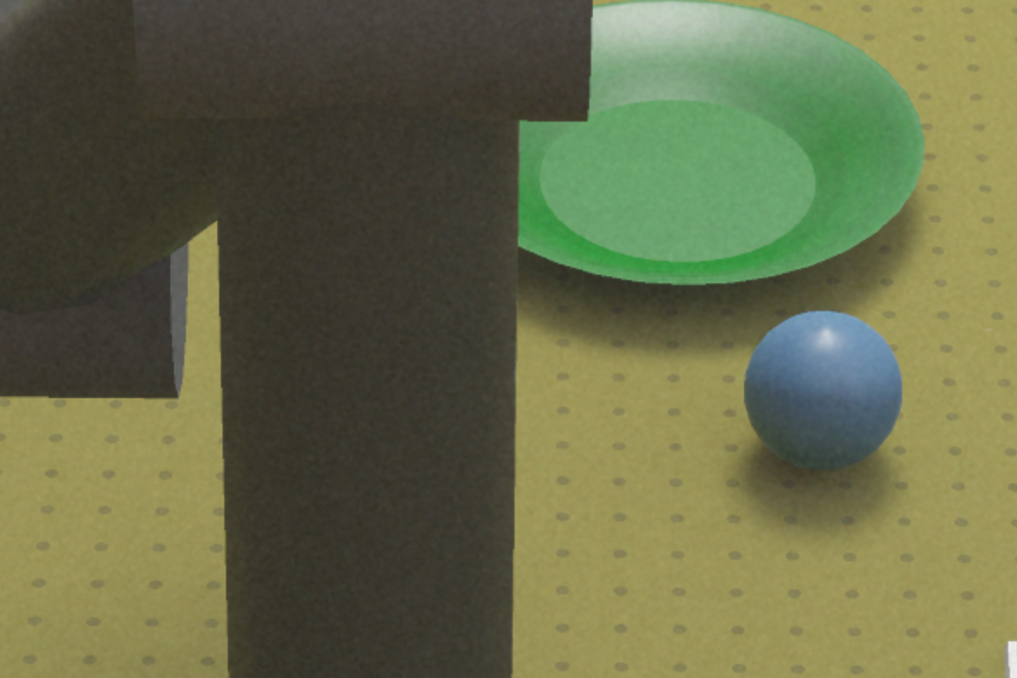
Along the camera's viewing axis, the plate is 1.94m out.
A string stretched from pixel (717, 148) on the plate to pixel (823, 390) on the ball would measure 0.19m.
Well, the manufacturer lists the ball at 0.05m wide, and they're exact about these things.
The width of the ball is 0.05m.
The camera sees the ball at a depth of 1.74m.
